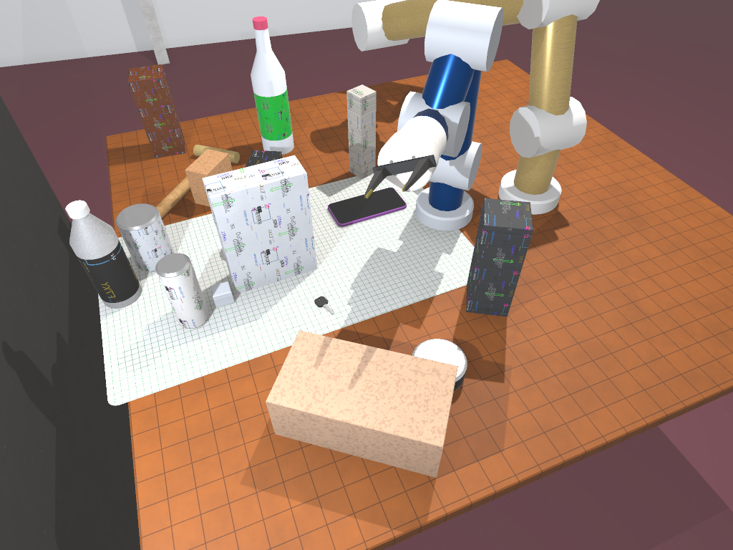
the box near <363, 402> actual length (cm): 23.2
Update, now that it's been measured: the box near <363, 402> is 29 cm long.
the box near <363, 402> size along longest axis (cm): 29
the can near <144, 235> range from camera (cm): 111.3
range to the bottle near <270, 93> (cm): 139.8
